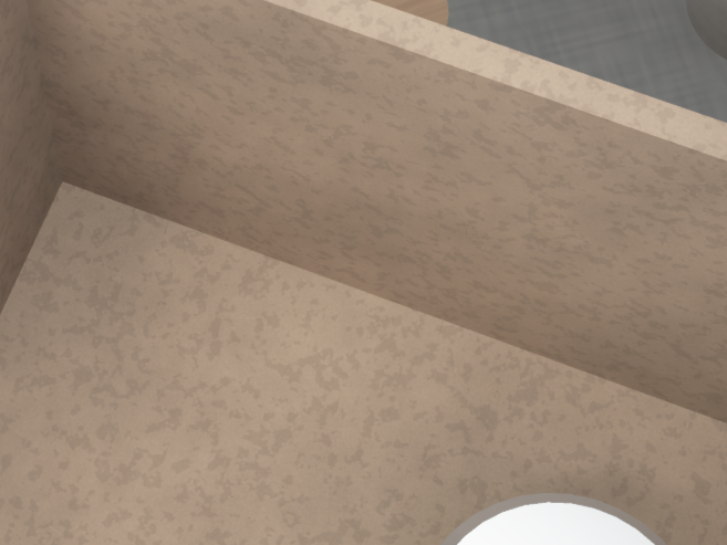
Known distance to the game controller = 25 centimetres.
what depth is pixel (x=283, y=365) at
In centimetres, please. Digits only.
65
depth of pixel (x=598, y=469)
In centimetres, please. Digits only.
65
